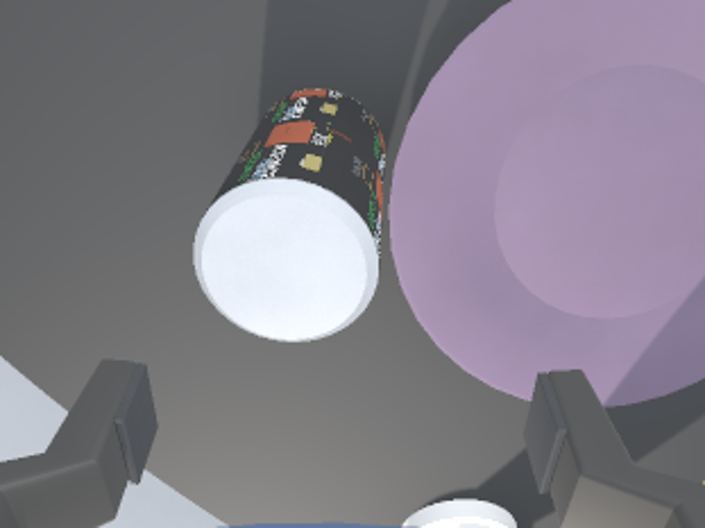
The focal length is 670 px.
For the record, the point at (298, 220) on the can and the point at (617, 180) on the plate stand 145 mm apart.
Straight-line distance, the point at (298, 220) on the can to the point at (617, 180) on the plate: 145 mm.
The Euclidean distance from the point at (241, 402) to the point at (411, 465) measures 92 mm.
